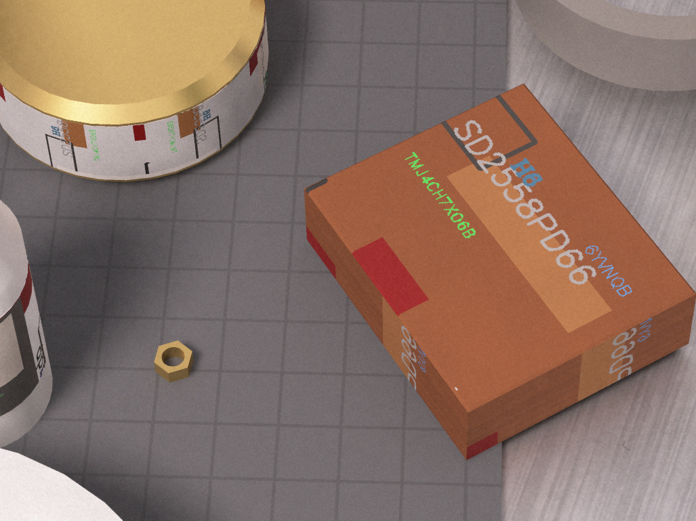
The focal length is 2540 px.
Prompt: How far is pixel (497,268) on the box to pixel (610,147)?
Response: about 0.08 m

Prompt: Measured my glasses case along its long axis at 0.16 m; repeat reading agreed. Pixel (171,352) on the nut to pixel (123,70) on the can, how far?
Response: about 0.084 m

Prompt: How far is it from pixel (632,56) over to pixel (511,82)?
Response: about 0.039 m

